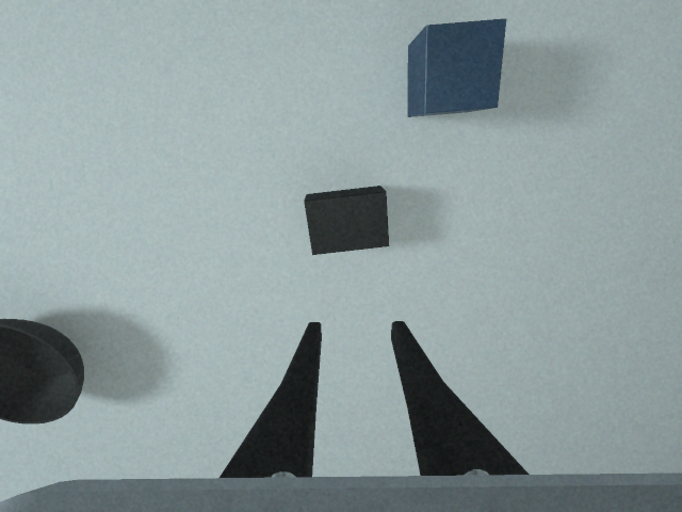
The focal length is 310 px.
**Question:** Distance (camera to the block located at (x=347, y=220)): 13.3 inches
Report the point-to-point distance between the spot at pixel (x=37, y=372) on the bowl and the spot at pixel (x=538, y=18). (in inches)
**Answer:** 30.2 inches

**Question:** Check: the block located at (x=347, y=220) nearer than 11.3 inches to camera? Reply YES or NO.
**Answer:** NO

